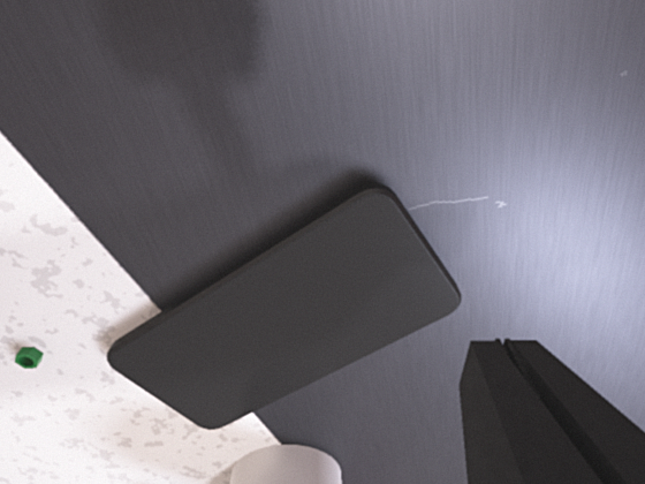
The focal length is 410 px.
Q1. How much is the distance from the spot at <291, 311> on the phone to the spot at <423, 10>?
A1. approx. 4.9 inches

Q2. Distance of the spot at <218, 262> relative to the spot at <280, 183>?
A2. approx. 1.8 inches

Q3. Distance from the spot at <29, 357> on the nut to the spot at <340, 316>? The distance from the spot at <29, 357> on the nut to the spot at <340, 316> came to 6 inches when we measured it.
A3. 6 inches

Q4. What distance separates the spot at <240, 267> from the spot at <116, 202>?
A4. approx. 2.2 inches

